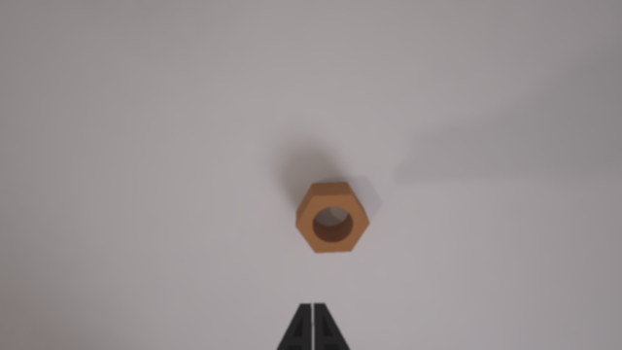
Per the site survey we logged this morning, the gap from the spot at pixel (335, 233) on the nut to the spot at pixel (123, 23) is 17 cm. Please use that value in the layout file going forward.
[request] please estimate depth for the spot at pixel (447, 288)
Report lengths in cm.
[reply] 24.2 cm
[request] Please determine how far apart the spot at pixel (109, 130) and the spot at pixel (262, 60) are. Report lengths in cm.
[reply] 10.1 cm
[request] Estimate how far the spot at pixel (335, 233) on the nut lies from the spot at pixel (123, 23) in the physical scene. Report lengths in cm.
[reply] 17 cm
